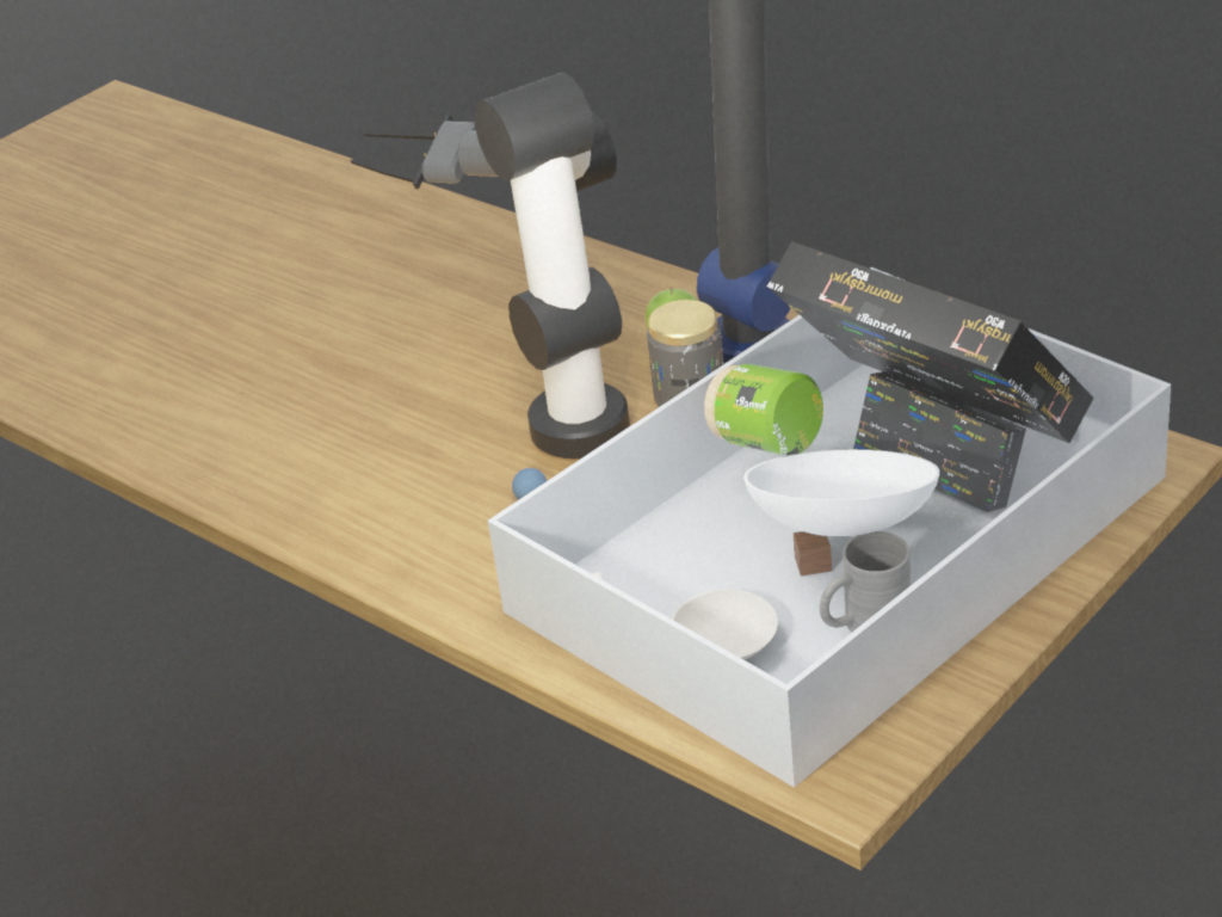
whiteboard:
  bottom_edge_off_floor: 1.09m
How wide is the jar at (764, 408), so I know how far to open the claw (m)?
The width across the jar at (764, 408) works out to 0.09m.
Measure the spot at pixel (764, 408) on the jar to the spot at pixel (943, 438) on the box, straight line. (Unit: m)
The distance from the spot at pixel (764, 408) on the jar to the spot at pixel (943, 438) on the box is 0.21m.
